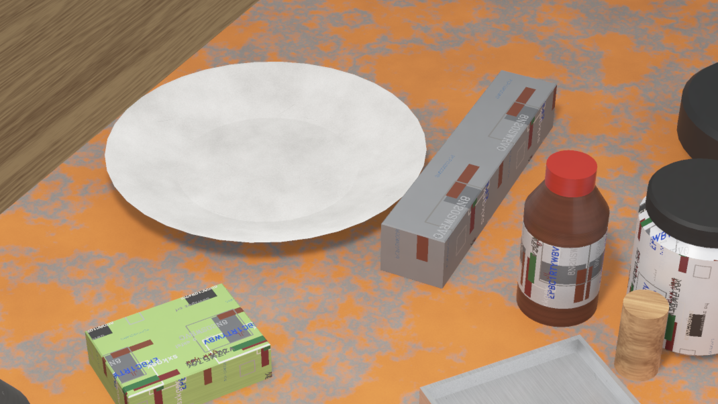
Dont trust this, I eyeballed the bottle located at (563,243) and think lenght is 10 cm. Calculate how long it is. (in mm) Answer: Approx. 112 millimetres.
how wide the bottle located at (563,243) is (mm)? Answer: Approx. 50 millimetres.
